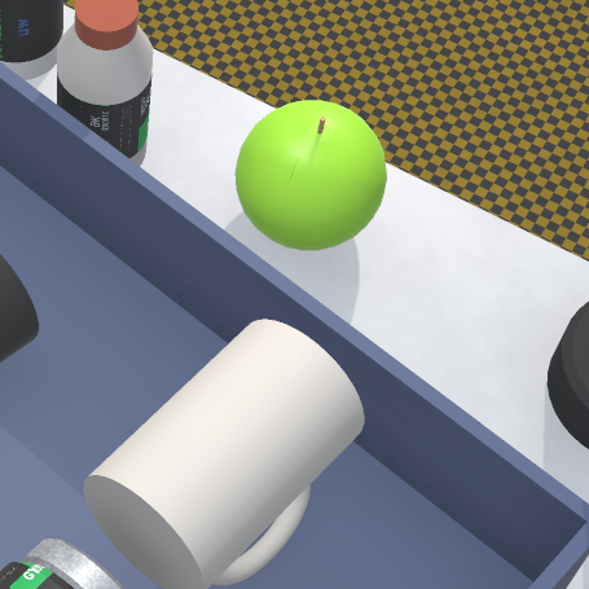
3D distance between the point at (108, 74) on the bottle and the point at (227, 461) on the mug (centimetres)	22.3
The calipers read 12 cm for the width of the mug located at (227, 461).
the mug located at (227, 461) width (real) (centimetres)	12
